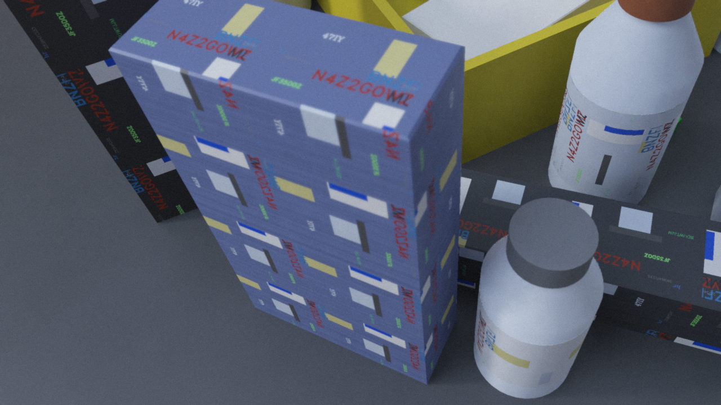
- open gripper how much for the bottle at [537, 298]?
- Around 0.044 metres
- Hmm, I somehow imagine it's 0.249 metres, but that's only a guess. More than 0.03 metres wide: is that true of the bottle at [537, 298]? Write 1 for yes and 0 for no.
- 1
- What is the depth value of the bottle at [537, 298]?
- Around 0.218 metres
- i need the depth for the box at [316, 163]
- Around 0.18 metres
